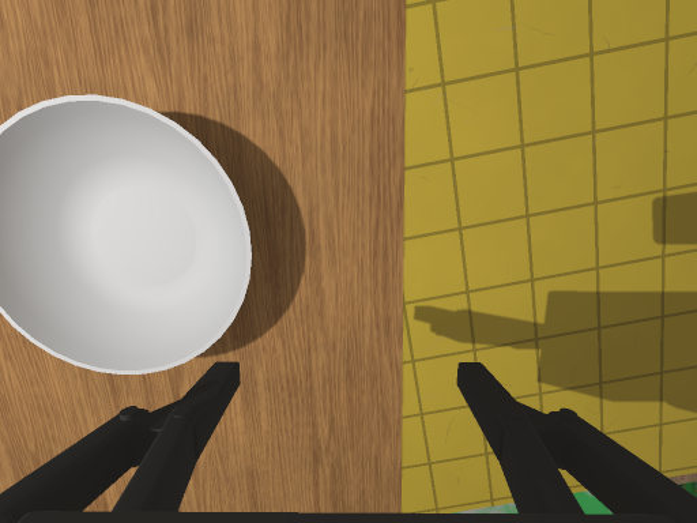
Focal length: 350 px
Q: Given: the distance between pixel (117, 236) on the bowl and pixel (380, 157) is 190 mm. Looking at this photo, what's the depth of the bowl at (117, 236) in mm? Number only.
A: 242
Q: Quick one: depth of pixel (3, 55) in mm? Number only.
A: 220
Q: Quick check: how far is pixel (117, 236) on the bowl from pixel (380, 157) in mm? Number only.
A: 190
